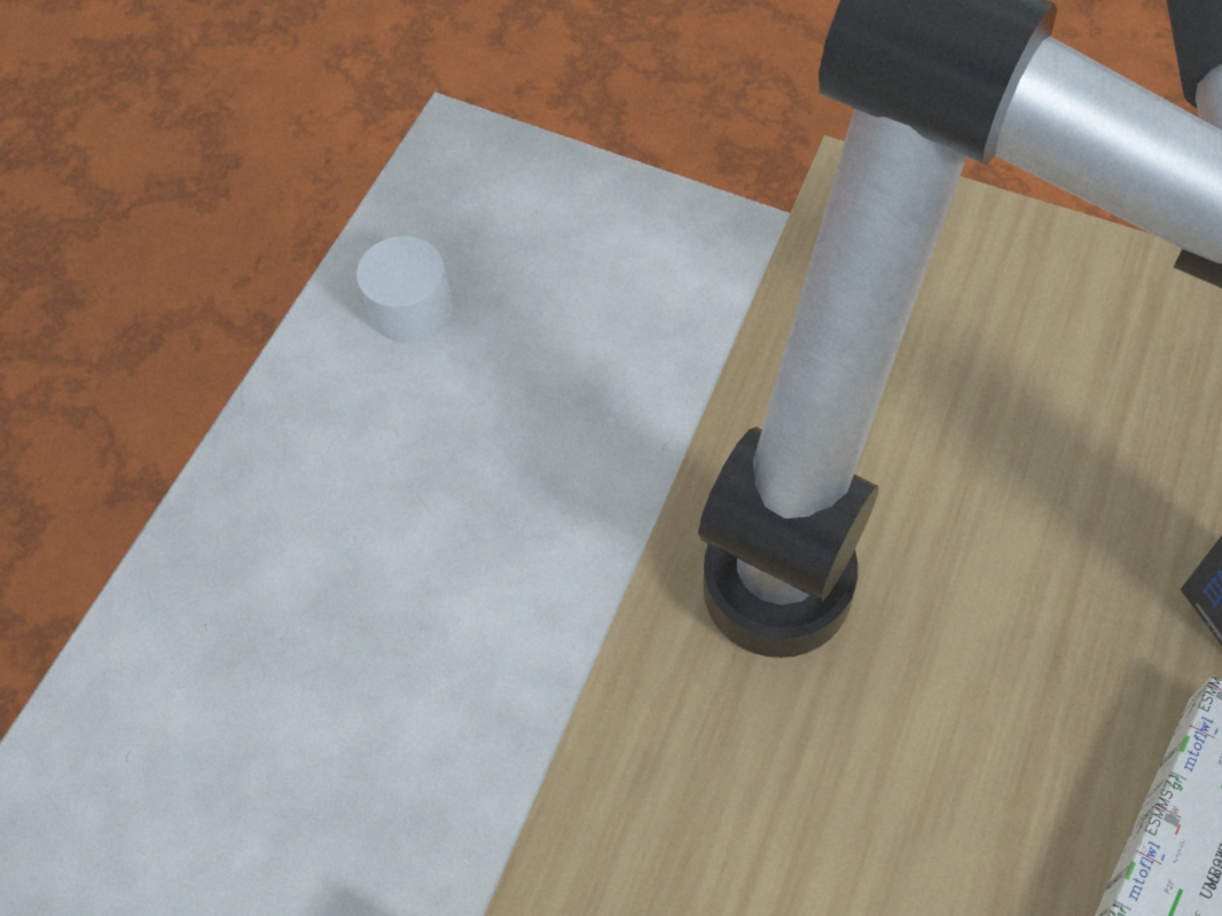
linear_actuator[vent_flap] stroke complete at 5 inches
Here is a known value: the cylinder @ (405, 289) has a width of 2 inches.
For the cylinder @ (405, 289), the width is 2 inches.
